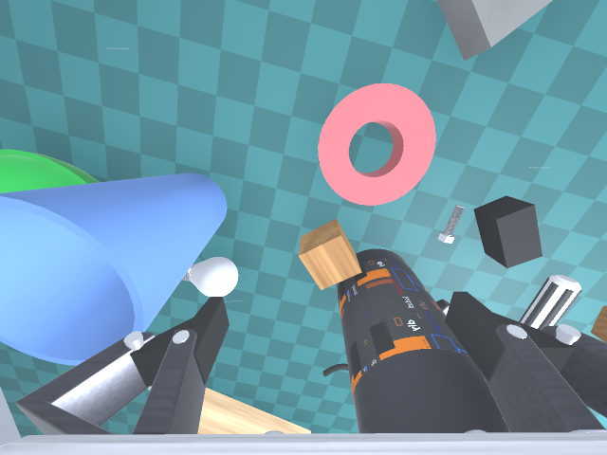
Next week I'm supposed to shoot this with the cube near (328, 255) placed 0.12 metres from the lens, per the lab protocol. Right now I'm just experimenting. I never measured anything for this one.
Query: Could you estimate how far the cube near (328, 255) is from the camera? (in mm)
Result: Around 147 millimetres
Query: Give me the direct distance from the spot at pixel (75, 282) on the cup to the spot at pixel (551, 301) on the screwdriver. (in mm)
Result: Around 308 millimetres
